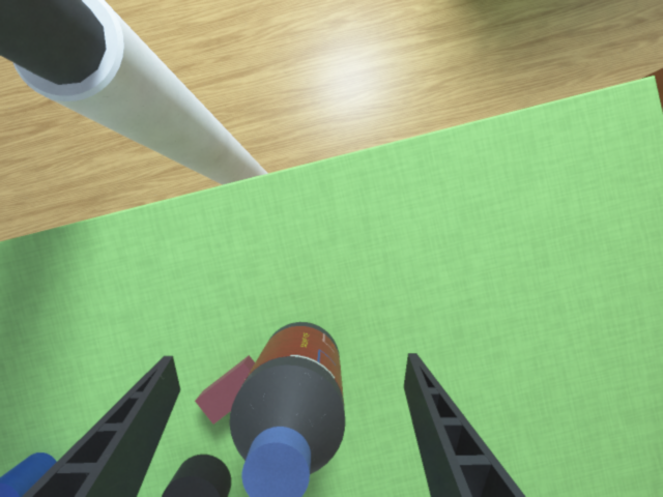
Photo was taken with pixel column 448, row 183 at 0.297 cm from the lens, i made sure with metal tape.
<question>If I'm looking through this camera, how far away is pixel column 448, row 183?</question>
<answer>About 0.297 m, going by the photo. Is 0.297 cm a typo?</answer>
